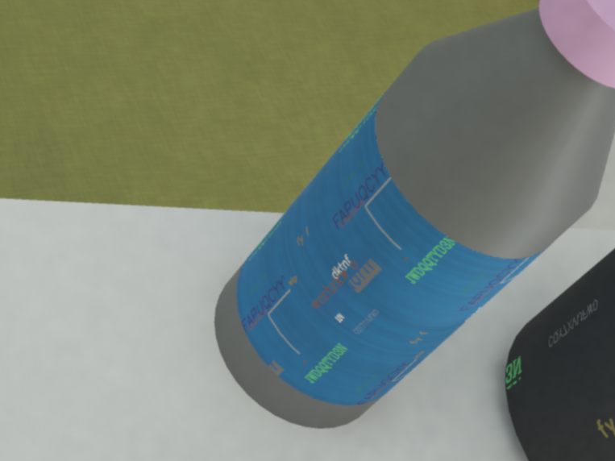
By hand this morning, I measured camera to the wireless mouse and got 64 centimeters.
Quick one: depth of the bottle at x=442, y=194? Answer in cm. Estimated at 30.6 centimeters.
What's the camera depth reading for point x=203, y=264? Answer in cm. It's 39.6 centimeters away.
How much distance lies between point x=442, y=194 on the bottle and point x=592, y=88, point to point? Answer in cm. It comes to 4.2 centimeters.
